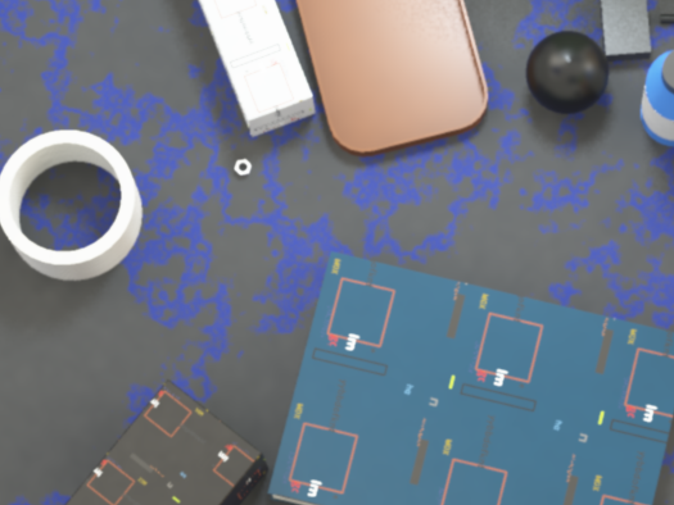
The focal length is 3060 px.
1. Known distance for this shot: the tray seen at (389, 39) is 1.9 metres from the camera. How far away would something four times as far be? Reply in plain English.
That would be 7.6 metres.
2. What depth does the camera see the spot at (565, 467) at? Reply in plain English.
The depth is 1.81 metres.
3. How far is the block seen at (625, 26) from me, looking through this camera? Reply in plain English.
It's 1.88 metres away.
